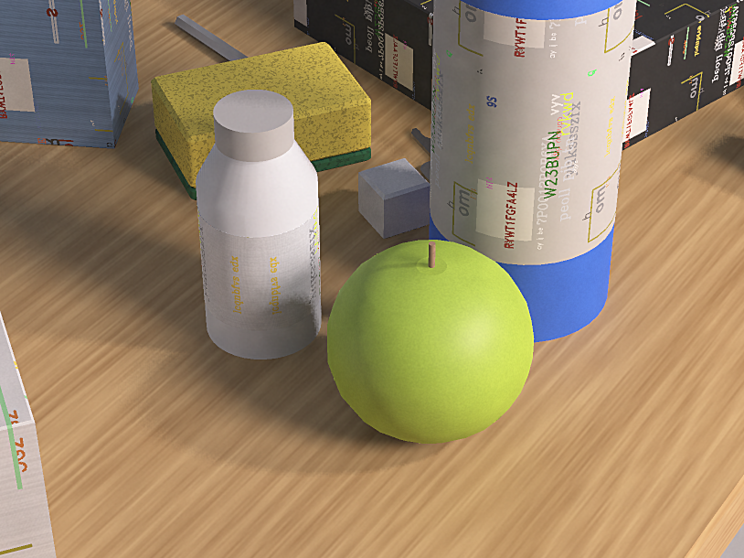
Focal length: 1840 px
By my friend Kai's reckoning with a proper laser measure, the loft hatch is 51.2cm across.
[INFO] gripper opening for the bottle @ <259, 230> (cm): 4.6
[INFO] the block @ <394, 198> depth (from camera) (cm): 78.9
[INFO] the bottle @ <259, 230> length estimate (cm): 11
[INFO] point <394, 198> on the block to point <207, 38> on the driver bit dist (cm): 18.3
